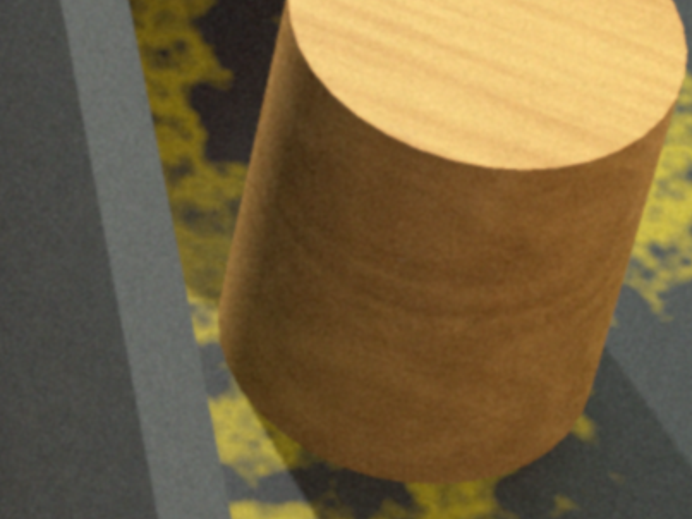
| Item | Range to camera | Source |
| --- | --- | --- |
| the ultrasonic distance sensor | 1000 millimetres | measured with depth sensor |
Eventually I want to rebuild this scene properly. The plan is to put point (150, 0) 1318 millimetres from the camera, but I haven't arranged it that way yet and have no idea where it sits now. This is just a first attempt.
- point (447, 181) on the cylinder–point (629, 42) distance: 35 millimetres
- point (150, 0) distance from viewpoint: 772 millimetres
